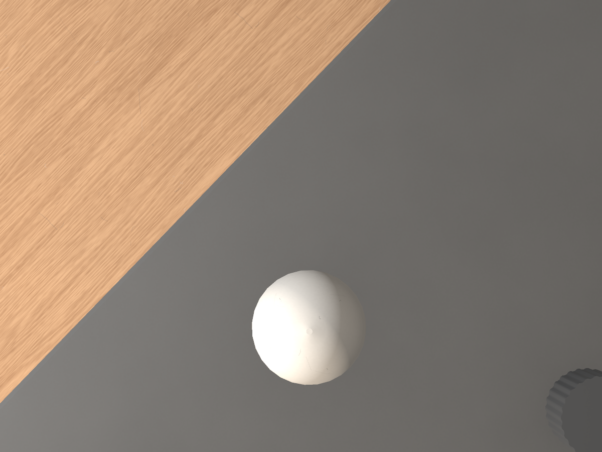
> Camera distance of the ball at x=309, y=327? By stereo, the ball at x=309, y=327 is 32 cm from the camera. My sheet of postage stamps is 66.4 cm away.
32 cm
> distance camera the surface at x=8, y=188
108.9 cm
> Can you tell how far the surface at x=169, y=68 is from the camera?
109.3 cm
